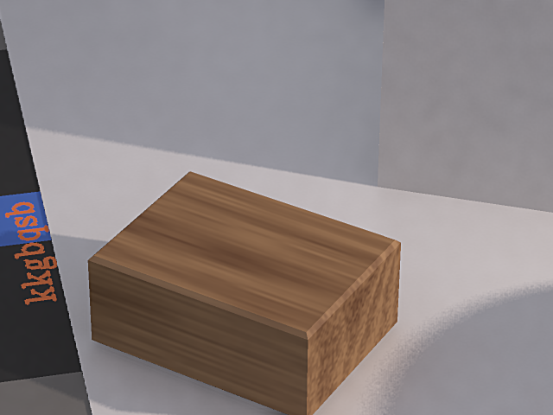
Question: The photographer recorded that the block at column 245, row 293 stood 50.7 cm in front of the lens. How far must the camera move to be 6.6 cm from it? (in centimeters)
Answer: 44.1

